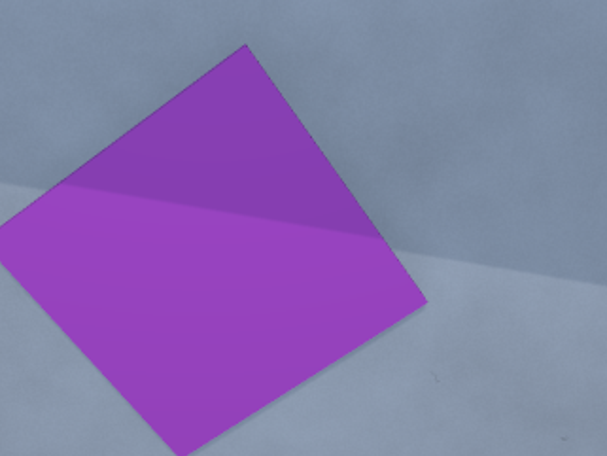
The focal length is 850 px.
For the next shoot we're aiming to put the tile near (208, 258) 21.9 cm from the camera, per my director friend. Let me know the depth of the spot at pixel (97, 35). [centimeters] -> ~21.1 cm
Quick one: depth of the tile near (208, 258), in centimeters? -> ~23 cm
